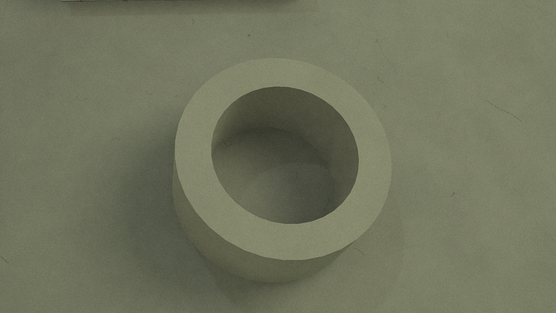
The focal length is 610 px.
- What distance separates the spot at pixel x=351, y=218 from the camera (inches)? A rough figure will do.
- Approximately 12 inches
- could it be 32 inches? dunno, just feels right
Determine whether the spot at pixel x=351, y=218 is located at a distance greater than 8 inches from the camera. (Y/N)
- Y
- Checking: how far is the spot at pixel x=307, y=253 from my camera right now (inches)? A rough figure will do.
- Approximately 11 inches
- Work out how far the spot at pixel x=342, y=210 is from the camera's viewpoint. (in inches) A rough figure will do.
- Approximately 12 inches
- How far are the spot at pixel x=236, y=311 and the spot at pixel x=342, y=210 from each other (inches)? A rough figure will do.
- Approximately 3 inches
